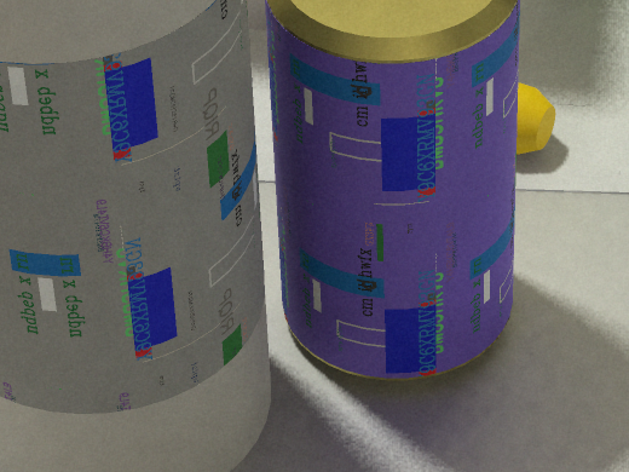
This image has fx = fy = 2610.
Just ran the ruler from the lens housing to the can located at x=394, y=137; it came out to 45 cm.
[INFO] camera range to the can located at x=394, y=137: 45 cm
